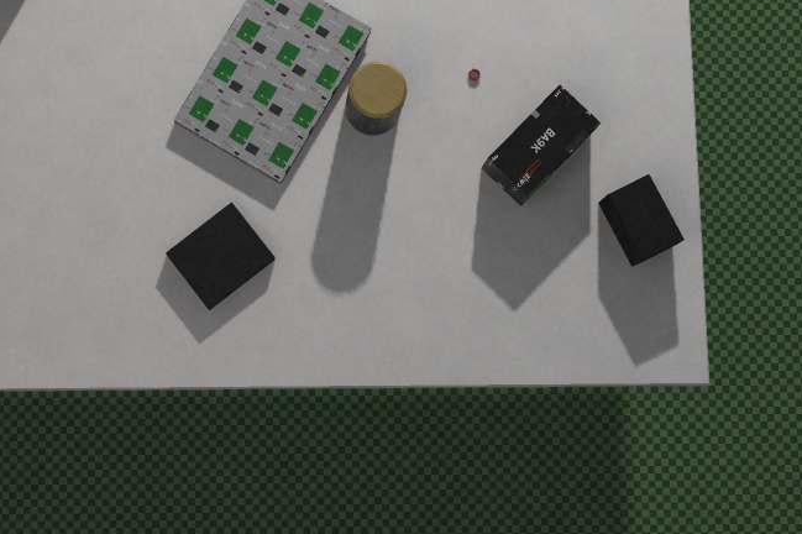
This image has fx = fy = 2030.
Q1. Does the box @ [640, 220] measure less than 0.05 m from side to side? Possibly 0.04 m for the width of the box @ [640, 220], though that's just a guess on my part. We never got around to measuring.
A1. No

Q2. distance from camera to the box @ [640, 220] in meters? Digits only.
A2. 2.31

